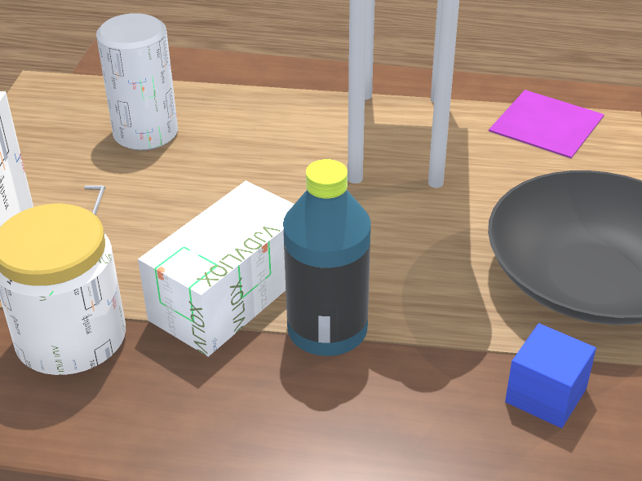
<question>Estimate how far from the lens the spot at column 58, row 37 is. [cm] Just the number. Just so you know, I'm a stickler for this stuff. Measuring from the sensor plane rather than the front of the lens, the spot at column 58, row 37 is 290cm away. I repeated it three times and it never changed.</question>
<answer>290</answer>
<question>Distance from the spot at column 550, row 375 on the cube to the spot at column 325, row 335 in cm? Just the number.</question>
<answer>17.6</answer>
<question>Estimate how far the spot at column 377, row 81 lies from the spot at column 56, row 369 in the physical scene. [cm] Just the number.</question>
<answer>51.8</answer>
